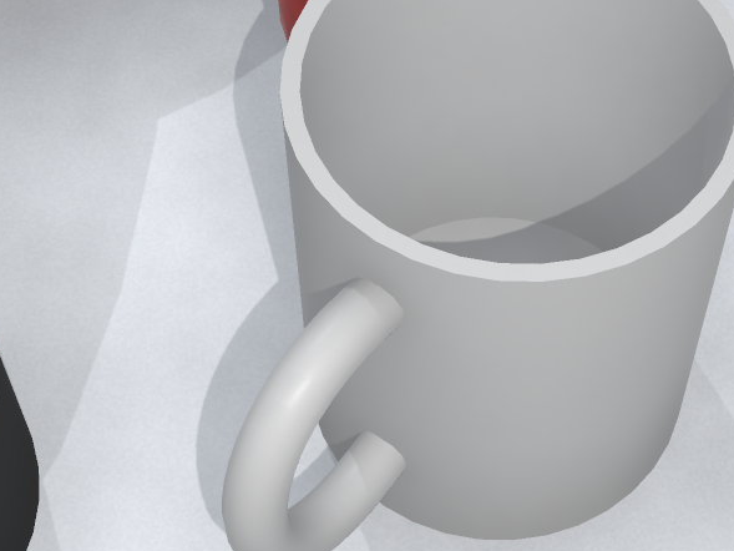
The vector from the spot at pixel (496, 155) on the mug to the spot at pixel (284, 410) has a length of 10.1 cm.
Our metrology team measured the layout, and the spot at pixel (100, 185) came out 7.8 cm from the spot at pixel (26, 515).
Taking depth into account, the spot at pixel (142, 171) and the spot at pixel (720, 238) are 14 cm apart.
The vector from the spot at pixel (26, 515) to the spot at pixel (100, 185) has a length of 7.8 cm.
